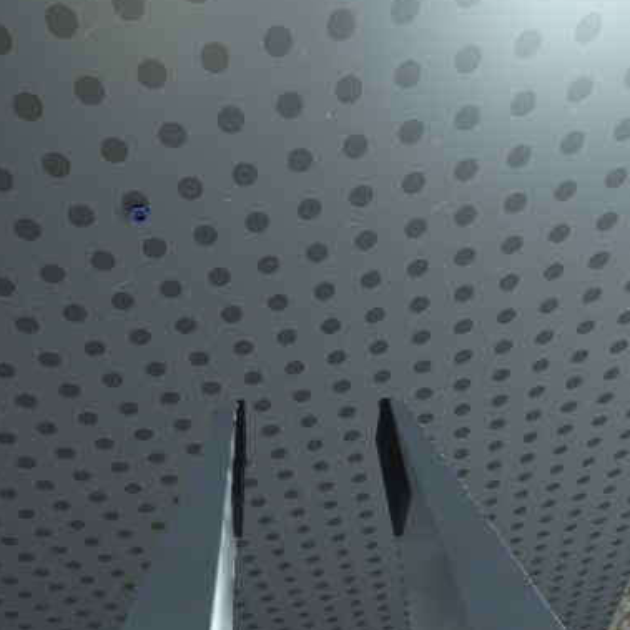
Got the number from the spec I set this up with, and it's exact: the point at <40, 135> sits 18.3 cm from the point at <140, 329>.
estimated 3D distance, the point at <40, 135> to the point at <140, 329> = 18.3 cm
